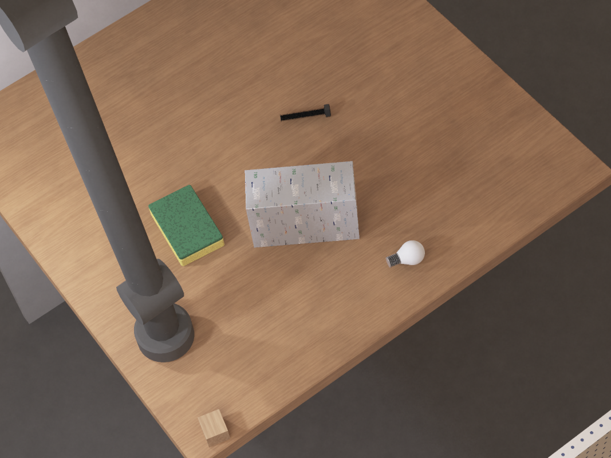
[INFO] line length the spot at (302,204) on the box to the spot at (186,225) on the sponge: 0.19 m
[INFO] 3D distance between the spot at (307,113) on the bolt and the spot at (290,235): 0.23 m
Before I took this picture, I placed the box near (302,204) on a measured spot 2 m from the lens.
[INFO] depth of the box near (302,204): 2 m
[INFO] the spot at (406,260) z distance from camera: 2.03 m
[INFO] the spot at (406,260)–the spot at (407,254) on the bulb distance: 0.01 m
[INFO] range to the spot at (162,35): 2.32 m
